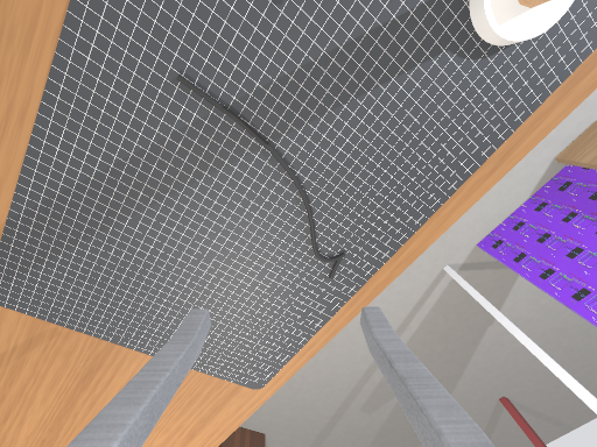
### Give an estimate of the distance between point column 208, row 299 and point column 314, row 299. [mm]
151

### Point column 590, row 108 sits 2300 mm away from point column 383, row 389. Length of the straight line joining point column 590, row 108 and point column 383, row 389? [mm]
2300

